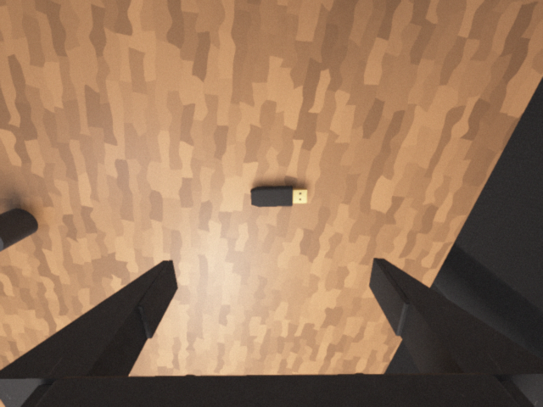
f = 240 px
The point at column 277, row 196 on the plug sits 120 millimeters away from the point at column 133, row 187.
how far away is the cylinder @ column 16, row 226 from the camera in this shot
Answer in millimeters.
Around 195 millimeters.
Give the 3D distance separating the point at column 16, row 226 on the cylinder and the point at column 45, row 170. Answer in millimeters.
Around 53 millimeters.
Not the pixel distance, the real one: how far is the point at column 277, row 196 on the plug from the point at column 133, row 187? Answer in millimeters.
120 millimeters.
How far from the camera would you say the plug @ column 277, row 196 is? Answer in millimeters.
Around 193 millimeters.
